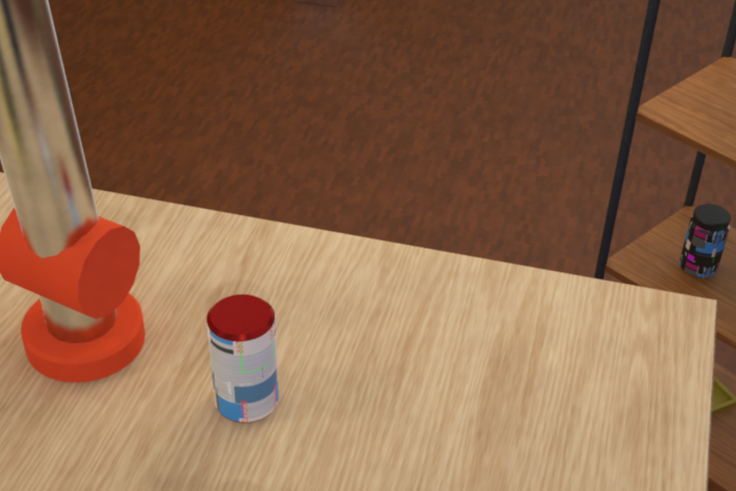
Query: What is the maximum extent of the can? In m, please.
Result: 0.132 m
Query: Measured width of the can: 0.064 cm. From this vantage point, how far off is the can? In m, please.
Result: 1.086 m
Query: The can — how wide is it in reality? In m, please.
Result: 0.064 cm can't be right. It looks like about 0.064 m.
